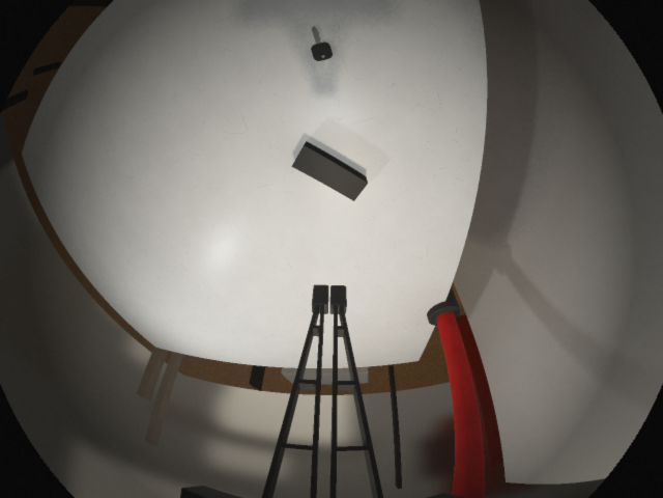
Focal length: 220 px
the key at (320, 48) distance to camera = 18.8 centimeters
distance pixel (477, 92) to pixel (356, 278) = 38.8 centimeters
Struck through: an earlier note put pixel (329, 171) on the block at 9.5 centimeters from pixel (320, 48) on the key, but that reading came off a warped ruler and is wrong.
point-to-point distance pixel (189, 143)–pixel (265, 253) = 23.8 centimeters
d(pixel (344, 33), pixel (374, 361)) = 87.3 centimeters
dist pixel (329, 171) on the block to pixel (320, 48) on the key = 16.4 centimeters
